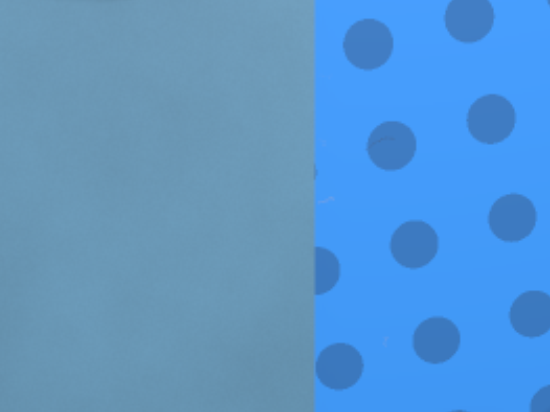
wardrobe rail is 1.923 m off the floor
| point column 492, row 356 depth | 0.236 m |
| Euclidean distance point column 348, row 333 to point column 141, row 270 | 0.053 m |
